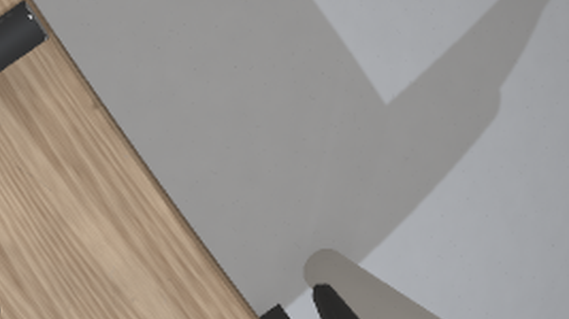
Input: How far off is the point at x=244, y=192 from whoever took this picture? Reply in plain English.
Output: Approximately 93.6 cm.
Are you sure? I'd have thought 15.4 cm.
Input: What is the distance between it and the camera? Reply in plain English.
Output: Maybe 93.6 cm.
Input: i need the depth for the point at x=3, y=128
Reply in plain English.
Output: Looks like 19.3 cm.
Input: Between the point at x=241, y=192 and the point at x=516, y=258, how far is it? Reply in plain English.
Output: About 72.9 cm.
